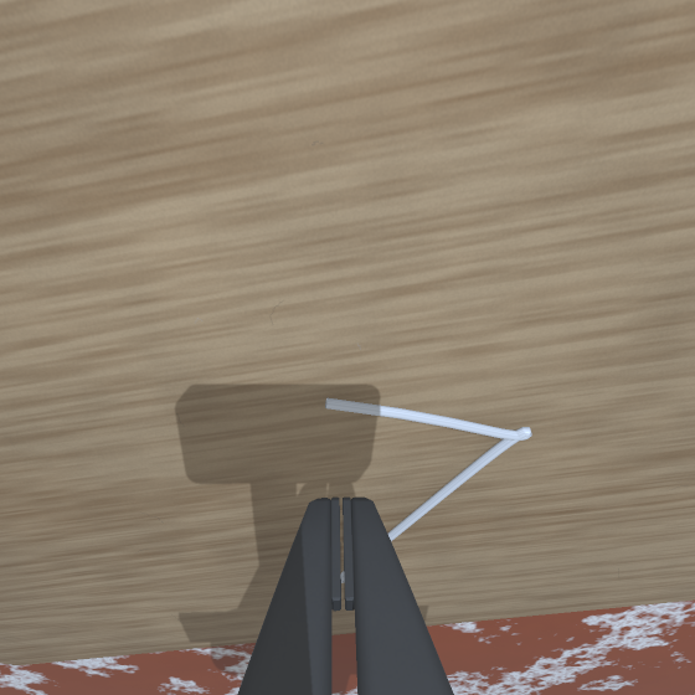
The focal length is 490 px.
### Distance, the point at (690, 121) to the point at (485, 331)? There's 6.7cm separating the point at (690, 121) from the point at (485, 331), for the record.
6.7cm

